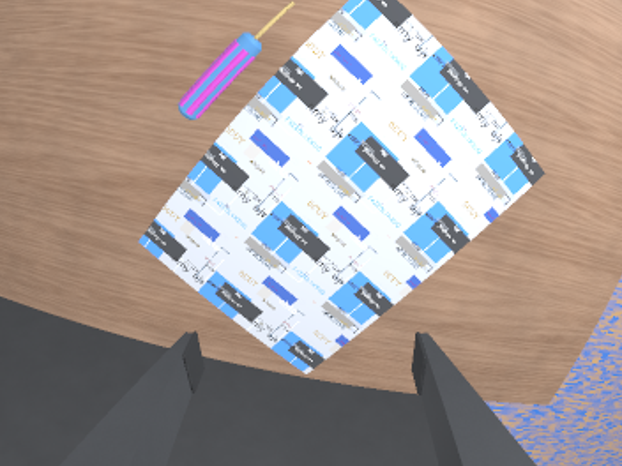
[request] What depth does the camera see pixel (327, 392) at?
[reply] 0.817 metres or so.
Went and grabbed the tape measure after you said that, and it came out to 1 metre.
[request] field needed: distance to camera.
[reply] It's 1 metre away.
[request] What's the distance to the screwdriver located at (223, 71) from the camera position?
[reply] The camera is 0.336 metres from the screwdriver located at (223, 71).
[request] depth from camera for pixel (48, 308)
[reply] The camera is 0.485 metres from pixel (48, 308).
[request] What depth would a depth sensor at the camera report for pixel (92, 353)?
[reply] That's 0.943 metres.
